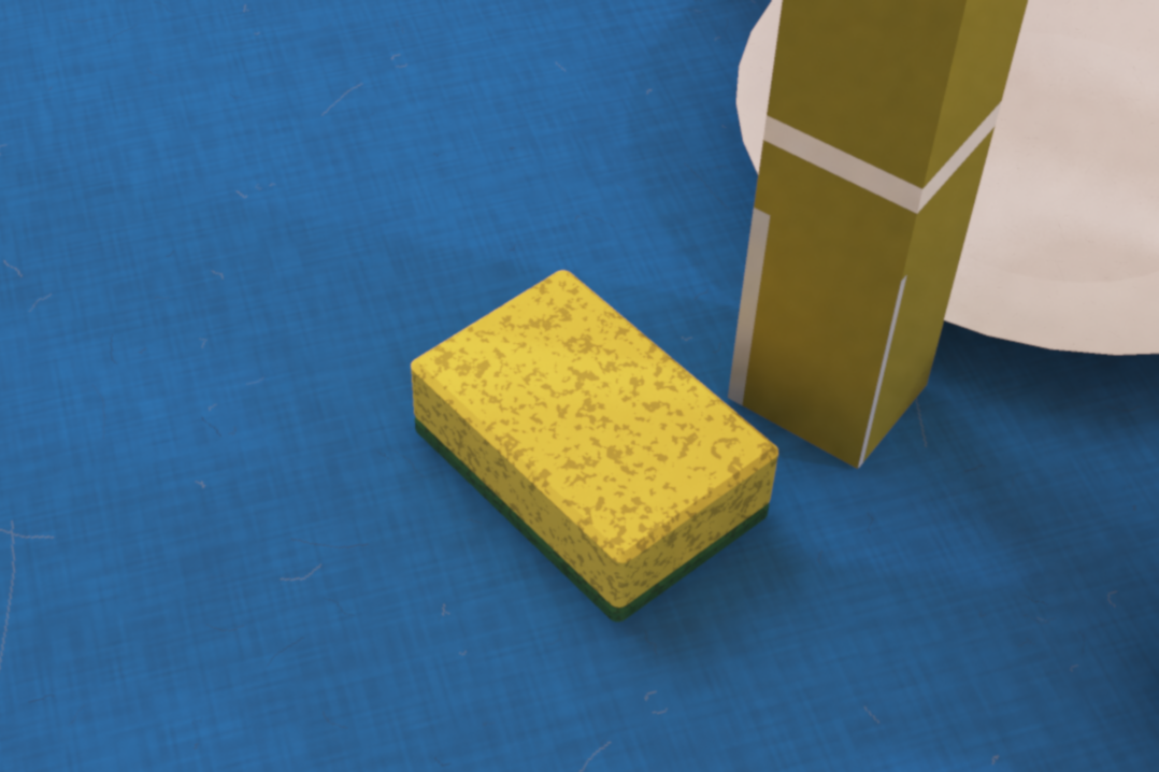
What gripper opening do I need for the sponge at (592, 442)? about 63 millimetres
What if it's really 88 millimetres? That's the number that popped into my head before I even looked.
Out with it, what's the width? about 63 millimetres
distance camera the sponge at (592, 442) about 499 millimetres
